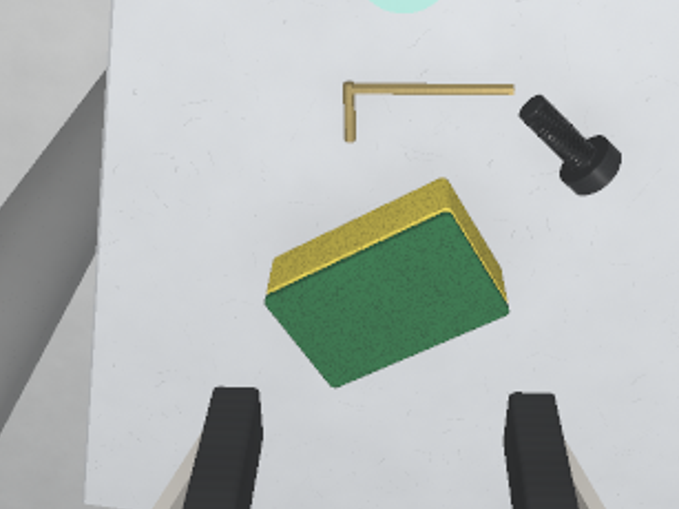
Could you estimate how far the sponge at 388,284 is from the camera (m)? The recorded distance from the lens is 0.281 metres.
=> 0.281
